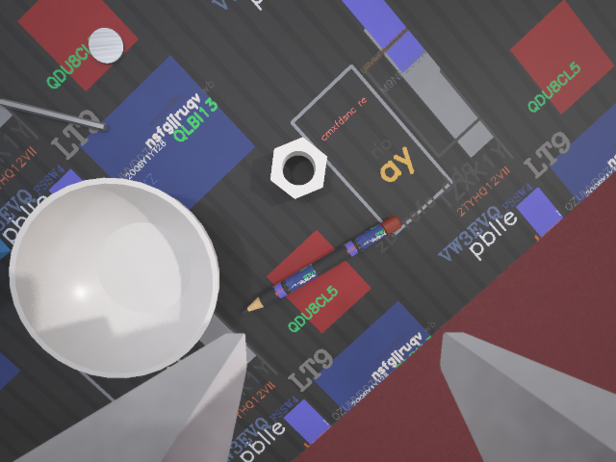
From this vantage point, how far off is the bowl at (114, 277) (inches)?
7.8
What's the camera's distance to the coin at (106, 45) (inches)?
7.4
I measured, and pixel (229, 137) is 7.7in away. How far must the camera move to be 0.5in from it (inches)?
7.2
